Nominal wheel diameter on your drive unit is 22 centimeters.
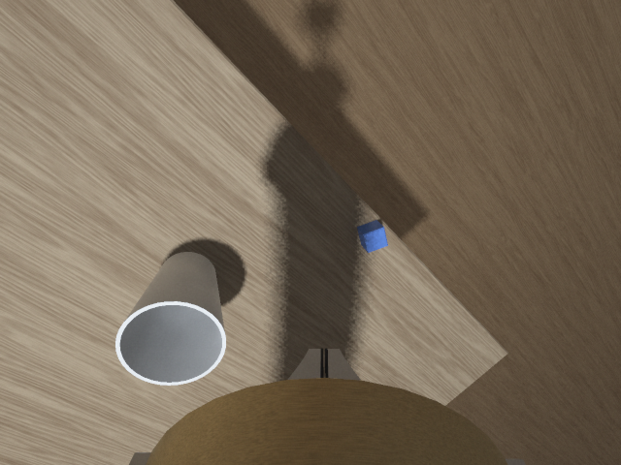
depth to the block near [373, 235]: 36.3 centimeters
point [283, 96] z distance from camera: 120.4 centimeters
